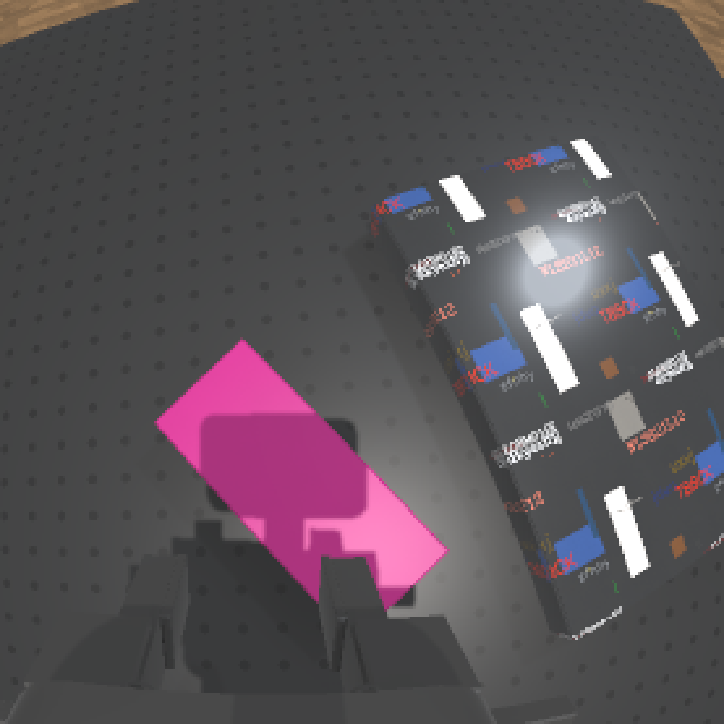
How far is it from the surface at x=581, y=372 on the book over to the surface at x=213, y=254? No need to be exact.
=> ~0.19m
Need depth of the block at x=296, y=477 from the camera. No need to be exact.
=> 0.2m or so.
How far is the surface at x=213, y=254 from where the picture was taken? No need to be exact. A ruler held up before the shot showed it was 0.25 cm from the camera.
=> It looks closer to 0.25m, so I'd double-check that 0.25 cm.
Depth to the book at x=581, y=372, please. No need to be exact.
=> Maybe 0.22m.
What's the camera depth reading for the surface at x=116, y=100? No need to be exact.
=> It's about 0.29m away.
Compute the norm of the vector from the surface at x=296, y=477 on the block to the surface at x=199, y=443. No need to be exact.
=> Roughly 0.04m.
